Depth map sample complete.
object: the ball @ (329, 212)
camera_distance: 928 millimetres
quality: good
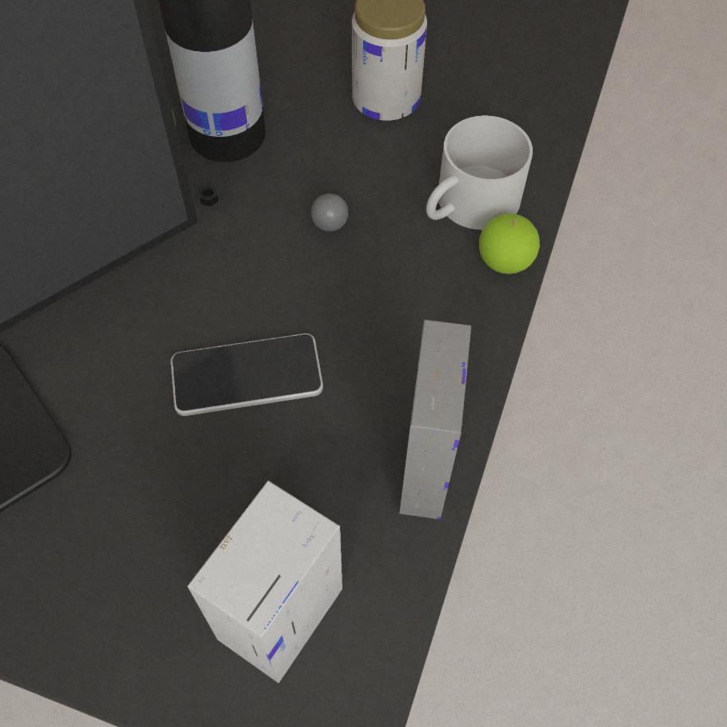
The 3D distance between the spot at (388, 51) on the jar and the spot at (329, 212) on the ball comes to 186 millimetres.
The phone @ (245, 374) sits 861 millimetres from the camera.
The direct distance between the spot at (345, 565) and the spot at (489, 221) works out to 380 millimetres.
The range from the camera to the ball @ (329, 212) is 928 millimetres.
